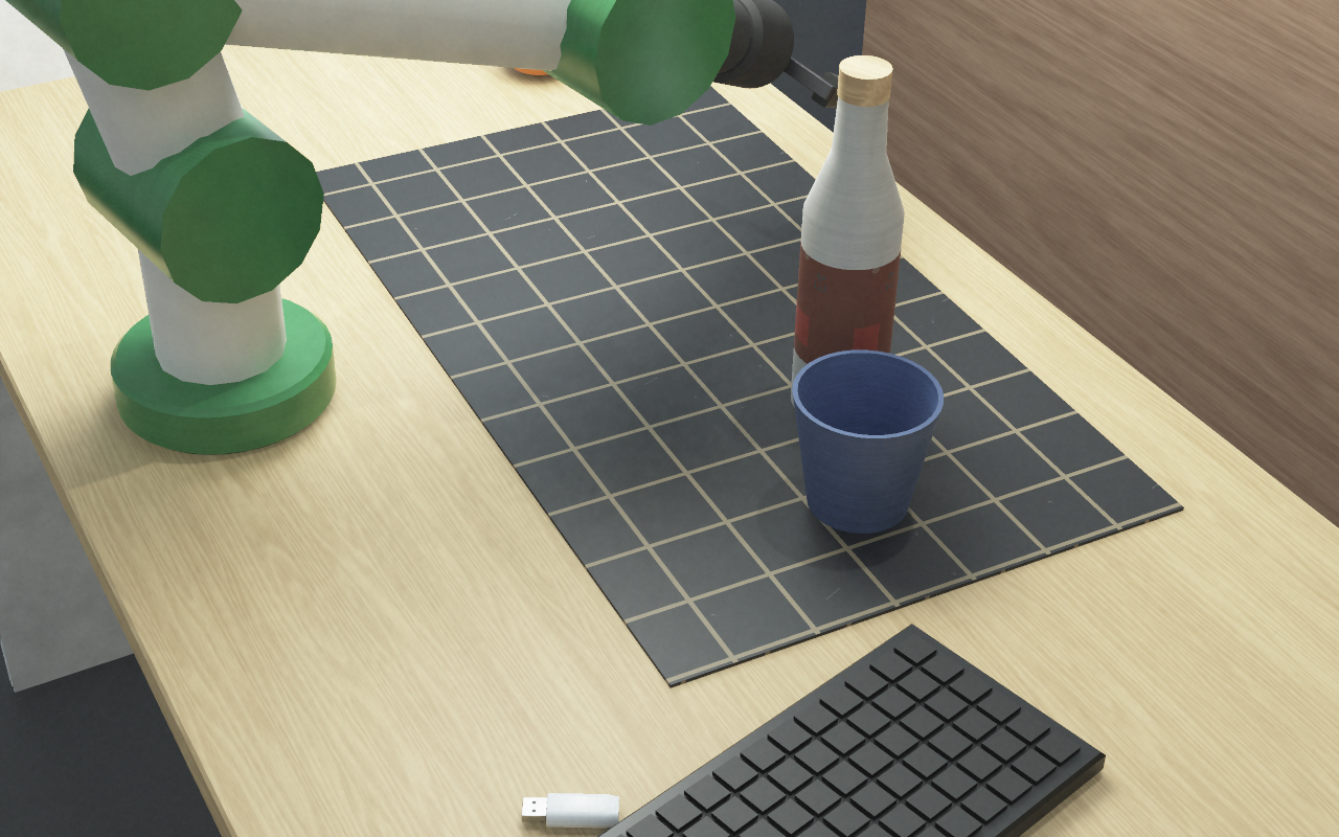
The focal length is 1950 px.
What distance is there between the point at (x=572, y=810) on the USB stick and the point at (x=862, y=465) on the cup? About 27 cm.
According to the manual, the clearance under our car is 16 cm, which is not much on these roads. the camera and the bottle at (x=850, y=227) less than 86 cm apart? No
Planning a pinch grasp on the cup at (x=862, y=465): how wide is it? Looks like 8 cm.
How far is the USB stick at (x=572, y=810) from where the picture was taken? About 95 cm from the camera.
